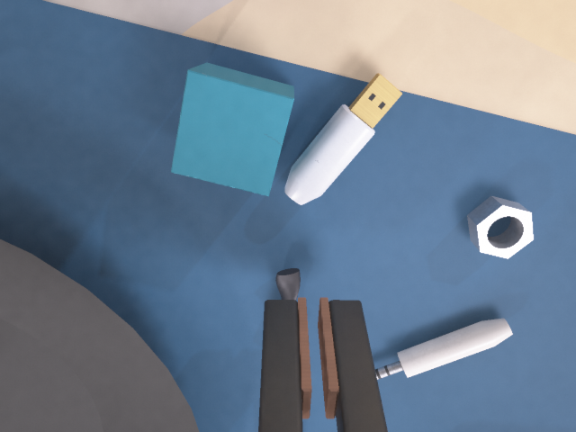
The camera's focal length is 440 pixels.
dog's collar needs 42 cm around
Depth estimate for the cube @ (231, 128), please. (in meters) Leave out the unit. 0.105
